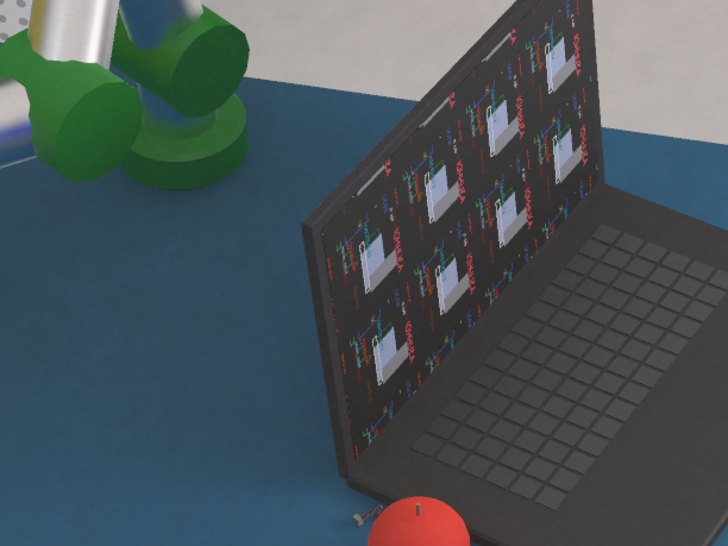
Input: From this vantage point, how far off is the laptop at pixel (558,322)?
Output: Along the camera's viewing axis, the laptop at pixel (558,322) is 213 cm out.
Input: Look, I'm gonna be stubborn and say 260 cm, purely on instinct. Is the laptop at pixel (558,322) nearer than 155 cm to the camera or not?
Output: No.
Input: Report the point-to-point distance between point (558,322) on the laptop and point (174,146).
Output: The vector from point (558,322) on the laptop to point (174,146) has a length of 32 cm.
